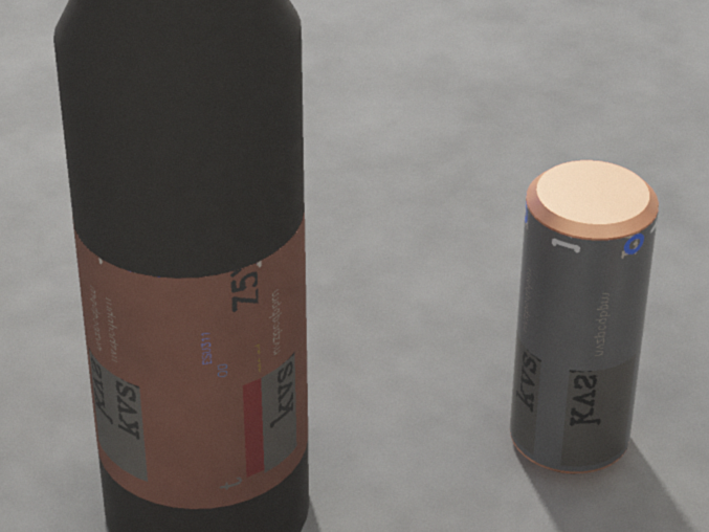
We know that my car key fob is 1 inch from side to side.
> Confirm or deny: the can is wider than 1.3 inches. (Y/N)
Y.
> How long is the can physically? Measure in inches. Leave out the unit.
5.5
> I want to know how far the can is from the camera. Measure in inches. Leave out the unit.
28.5
